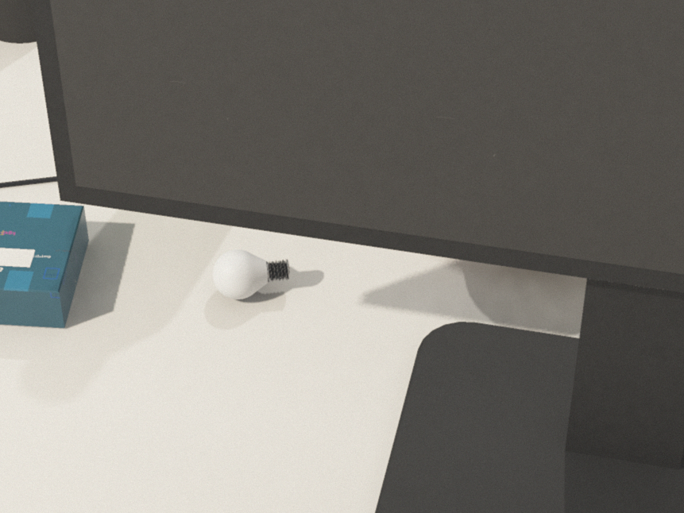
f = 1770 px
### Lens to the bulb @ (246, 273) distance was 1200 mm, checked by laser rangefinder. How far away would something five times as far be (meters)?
6 m.

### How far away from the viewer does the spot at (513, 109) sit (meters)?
Approximately 0.916 m.

